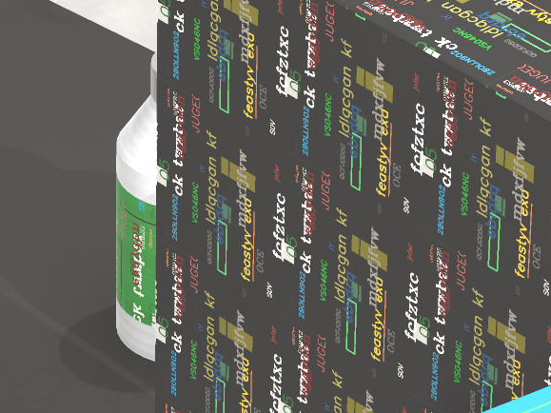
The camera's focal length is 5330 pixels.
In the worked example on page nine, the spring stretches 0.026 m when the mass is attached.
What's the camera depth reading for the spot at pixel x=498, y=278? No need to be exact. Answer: Somewhere near 1.7 m.
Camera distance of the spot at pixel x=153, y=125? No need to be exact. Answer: Estimated at 1.9 m.
